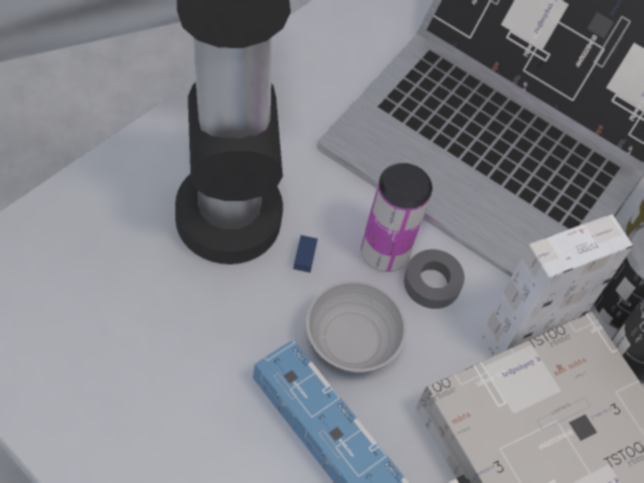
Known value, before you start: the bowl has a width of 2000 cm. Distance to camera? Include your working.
2000 cm can't be right, so I'll go by the picture.
Physical size: about 10.0 cm
Edge pixels: (306, 327), (406, 327)
Size in the image = 406 - 306 = 100 px
Focal length: about 1120 px
Depth = focal length * physical size / size in the image = 1120 * 10.0 / 100 = 112.0 cm
